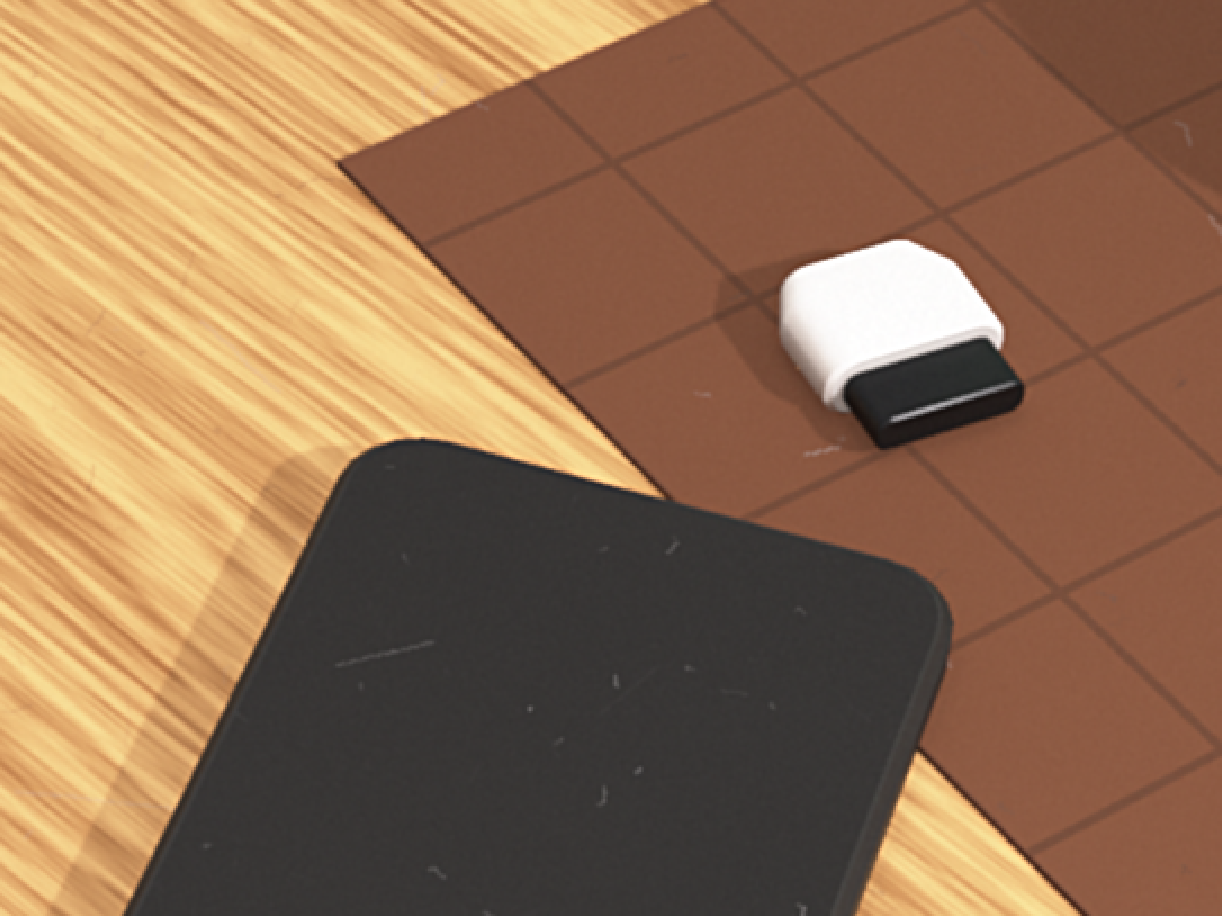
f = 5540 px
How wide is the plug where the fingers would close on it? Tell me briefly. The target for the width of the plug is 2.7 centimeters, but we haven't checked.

Measured across, the plug comes to 2.5 centimeters.

